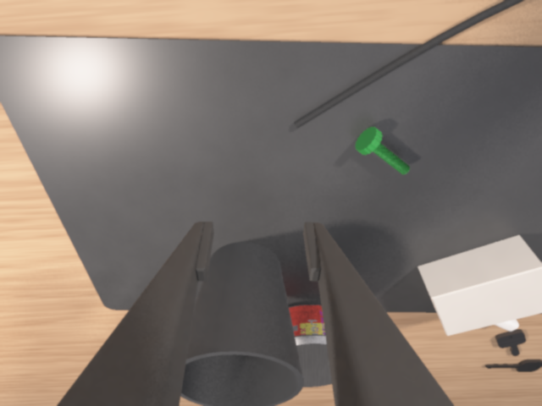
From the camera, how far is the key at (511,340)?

The distance from the camera to the key at (511,340) is 317 mm.

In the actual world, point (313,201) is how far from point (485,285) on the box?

The 3D distance between point (485,285) on the box and point (313,201) comes to 124 mm.

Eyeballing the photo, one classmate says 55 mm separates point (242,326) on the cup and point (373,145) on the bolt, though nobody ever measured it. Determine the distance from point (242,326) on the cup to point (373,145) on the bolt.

Measured in 3D, the distance from point (242,326) on the cup to point (373,145) on the bolt is 114 mm.

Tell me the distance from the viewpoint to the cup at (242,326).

The depth at the cup at (242,326) is 176 mm.

